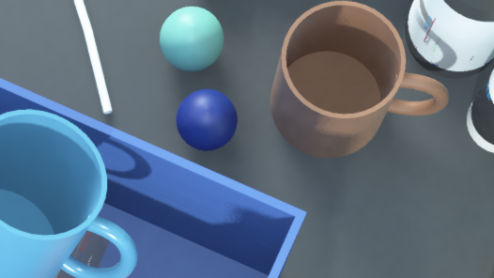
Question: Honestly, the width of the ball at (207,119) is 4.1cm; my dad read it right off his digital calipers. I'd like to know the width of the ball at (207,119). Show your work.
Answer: Actual span ≈ 4.1 cm (your figure)
So the width is 4.1 cm.
